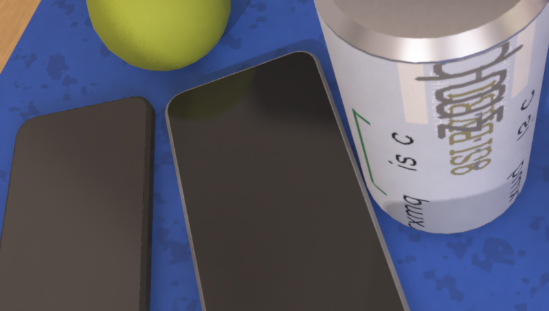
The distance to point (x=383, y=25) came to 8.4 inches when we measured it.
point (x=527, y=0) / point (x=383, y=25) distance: 1.7 inches.
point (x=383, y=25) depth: 8.4 inches.
